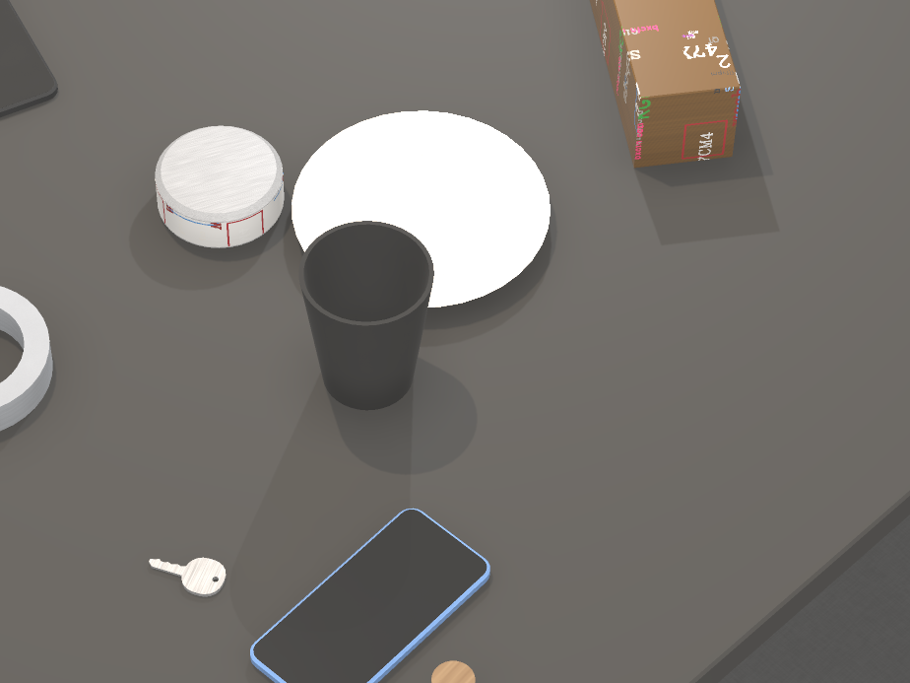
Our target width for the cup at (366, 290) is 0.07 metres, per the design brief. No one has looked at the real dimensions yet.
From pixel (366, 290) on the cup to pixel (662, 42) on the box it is 0.28 metres.
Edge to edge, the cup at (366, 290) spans 0.08 metres.
